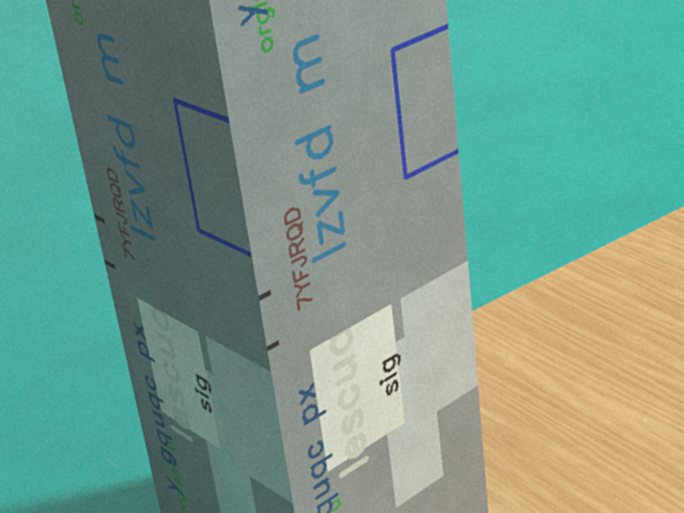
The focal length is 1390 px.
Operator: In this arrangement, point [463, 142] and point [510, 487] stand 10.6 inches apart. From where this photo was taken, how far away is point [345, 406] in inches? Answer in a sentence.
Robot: It's 14.4 inches away.
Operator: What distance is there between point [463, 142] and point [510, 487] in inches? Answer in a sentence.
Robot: It comes to 10.6 inches.
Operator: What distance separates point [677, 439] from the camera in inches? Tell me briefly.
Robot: 17.8 inches.
